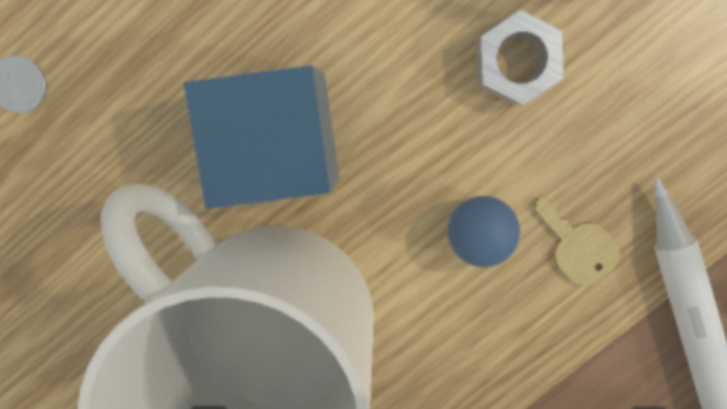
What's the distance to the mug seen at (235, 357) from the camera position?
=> roughly 27.2 cm
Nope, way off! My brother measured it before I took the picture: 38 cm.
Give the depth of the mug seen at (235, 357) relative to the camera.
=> 38 cm
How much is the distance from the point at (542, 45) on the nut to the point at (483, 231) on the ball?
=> roughly 11.1 cm
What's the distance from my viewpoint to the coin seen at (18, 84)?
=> roughly 36.1 cm
